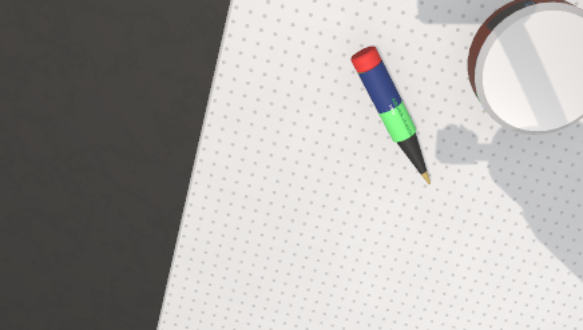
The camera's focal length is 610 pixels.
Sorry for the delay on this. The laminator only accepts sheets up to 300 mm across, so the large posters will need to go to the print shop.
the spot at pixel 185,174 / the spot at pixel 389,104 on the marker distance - 1110 mm
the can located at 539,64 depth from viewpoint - 364 mm
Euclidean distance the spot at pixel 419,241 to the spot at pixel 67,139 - 1169 mm
